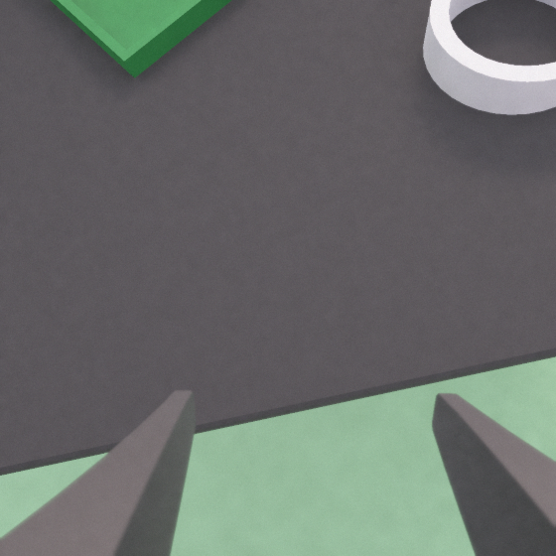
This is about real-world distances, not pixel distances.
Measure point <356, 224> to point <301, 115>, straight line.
about 0.079 meters
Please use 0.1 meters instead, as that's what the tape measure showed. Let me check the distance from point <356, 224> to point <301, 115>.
0.1 meters
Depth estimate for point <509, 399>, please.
about 1.099 meters
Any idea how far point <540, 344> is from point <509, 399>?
about 0.986 meters
